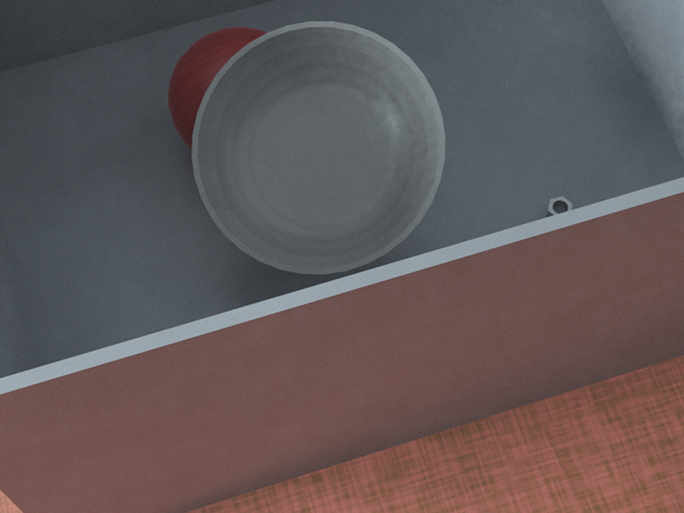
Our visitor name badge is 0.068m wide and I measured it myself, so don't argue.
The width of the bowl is 0.129m.
